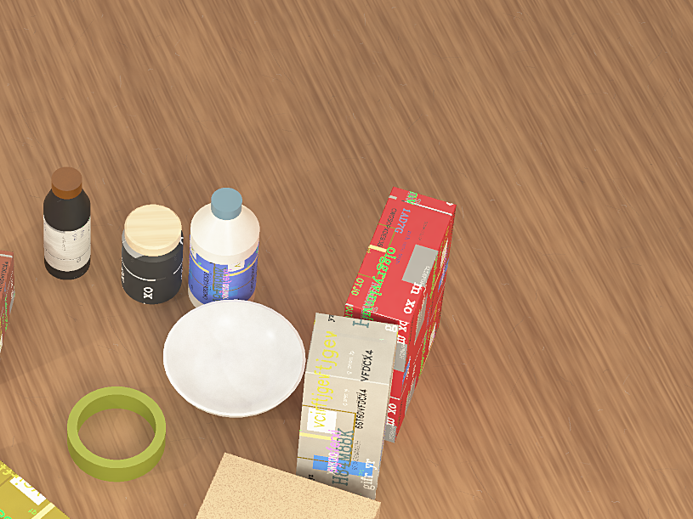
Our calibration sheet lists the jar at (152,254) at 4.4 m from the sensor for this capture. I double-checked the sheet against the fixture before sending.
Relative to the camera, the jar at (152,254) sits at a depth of 4.4 m.
